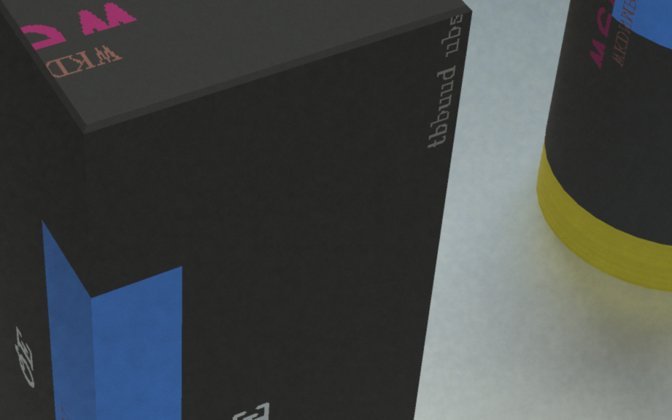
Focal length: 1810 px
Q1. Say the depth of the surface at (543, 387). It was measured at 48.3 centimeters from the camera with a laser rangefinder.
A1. According to the information above, 48.3 centimeters.

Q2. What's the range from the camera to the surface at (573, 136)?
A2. The depth is 49.9 centimeters.

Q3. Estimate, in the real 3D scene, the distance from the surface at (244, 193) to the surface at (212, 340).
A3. Straight line: 3.9 centimeters.

